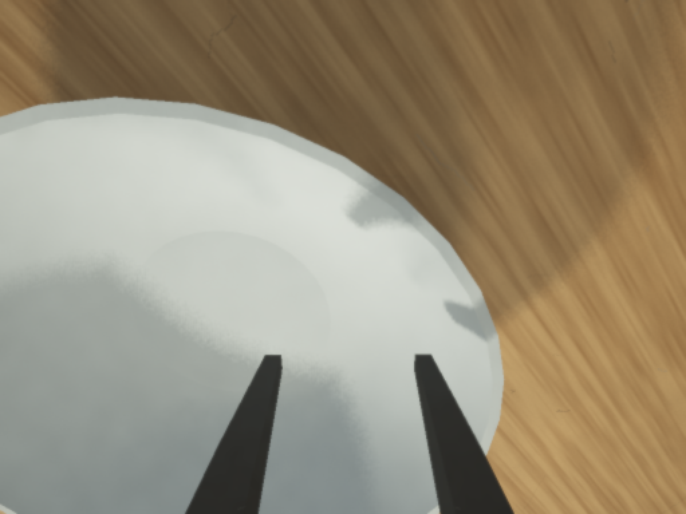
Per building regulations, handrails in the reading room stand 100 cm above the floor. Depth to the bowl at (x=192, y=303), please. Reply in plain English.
Estimated at 16.2 cm.
